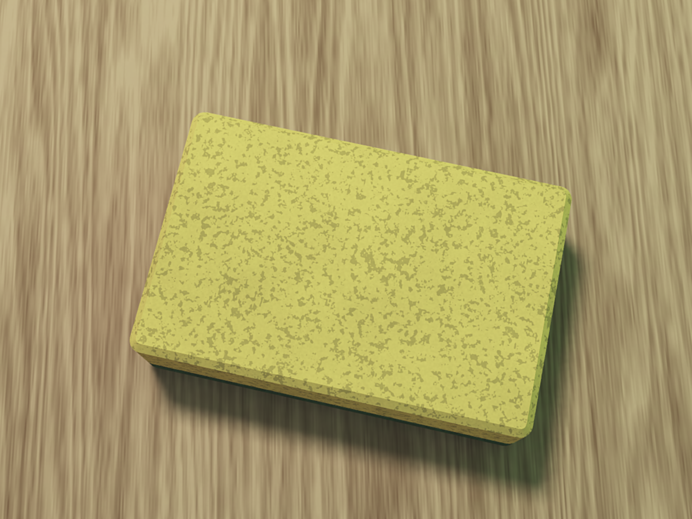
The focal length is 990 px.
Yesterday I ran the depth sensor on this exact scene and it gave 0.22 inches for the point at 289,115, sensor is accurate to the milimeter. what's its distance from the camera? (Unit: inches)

It looks closer to 12 inches, so I'd double-check that 0.22 inches.

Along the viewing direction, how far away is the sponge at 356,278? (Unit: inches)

10.3 inches

